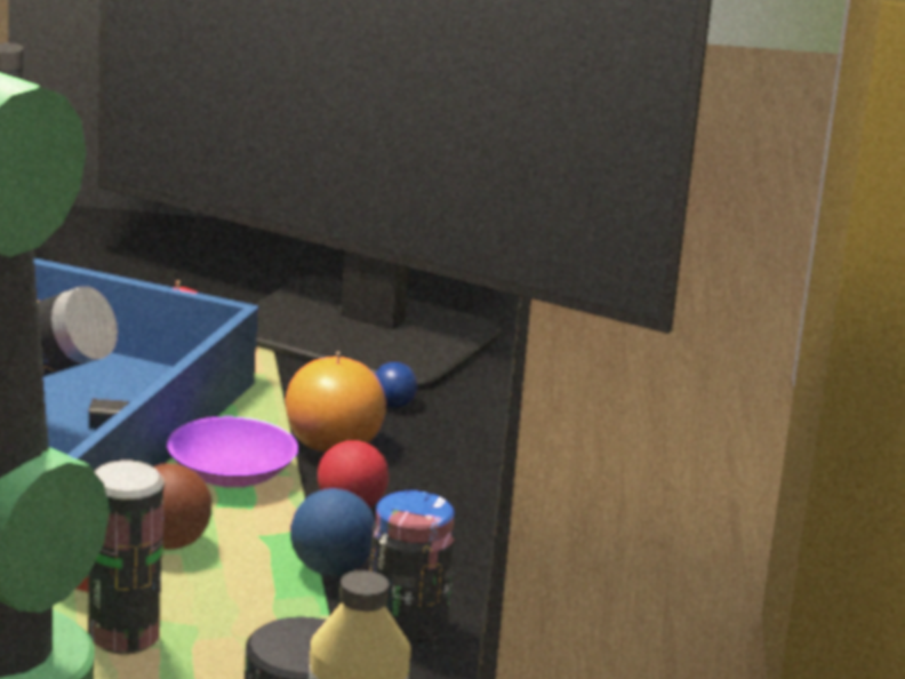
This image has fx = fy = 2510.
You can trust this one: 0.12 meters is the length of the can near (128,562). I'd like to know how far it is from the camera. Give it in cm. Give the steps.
Real size = 12.0 cm (given)
Opposite edges: (122, 653), (127, 463)
Apparent size = sqrt((127 - 122)^2 + (653 - 463)^2) = 190 px
Distance = focal length * real size / apparent size = 2510 * 12.0 / 190 = 158.5 cm
